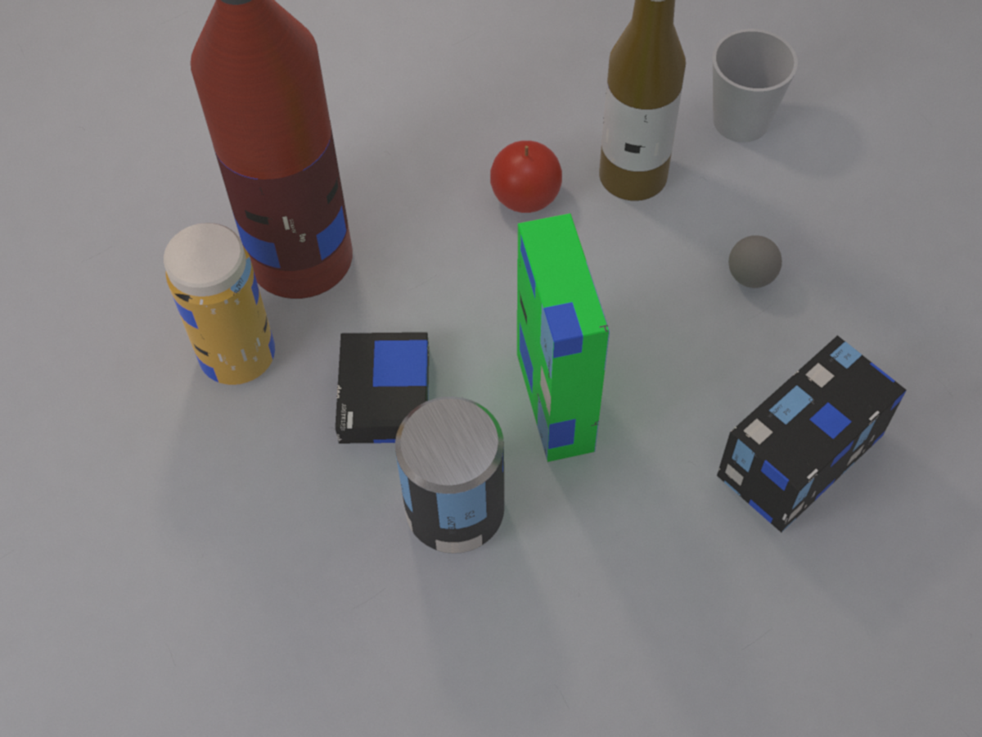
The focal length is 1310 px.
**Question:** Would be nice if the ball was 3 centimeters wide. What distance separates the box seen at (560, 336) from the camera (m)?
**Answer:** around 0.855 m

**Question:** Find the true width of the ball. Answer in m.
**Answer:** around 0.041 m

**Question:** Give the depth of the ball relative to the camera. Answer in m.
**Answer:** around 1.048 m

